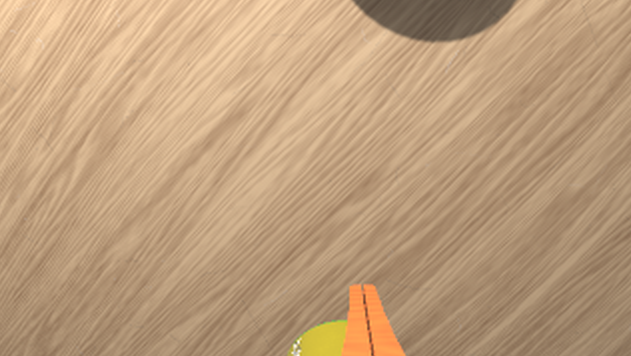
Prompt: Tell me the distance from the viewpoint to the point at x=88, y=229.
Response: approx. 26.8 centimetres

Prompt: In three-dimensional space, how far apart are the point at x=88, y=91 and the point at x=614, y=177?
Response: approx. 28.2 centimetres

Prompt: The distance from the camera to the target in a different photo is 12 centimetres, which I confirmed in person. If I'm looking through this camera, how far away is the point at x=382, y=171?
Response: approx. 26 centimetres

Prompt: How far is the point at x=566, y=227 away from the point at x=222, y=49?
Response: approx. 20.3 centimetres

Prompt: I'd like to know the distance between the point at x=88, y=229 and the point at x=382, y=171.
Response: approx. 15.9 centimetres

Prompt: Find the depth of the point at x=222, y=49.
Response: approx. 24.4 centimetres

